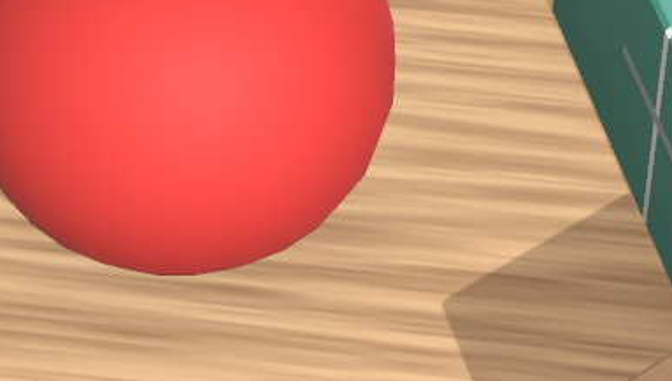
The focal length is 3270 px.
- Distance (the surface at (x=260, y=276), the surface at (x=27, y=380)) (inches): 1.6
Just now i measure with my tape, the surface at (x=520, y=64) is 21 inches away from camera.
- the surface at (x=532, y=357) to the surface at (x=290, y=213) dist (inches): 1.7
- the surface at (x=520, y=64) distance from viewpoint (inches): 21
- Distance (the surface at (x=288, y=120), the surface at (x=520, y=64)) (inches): 3.3
